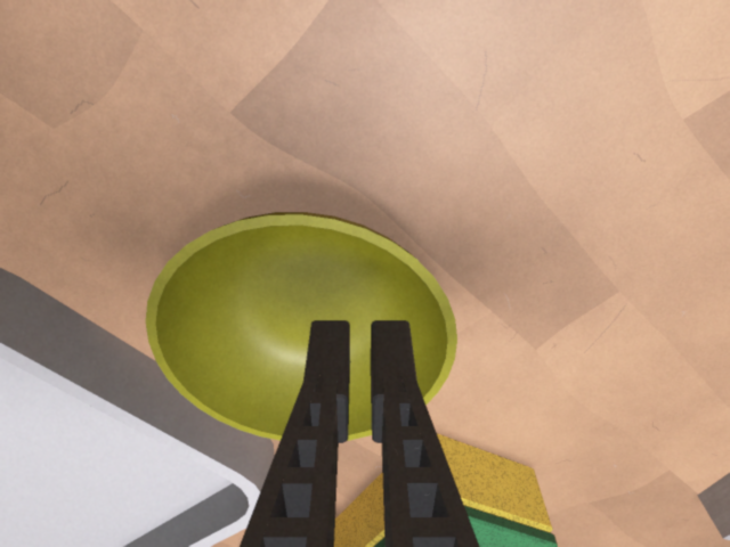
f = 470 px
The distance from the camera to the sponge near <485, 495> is 199 millimetres.
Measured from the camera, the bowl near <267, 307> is 168 millimetres away.
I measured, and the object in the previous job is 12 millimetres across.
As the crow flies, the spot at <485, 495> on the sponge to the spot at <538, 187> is 133 millimetres.
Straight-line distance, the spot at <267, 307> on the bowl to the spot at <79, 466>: 146 millimetres.
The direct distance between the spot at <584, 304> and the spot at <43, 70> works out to 185 millimetres.
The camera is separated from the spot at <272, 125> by 134 millimetres.
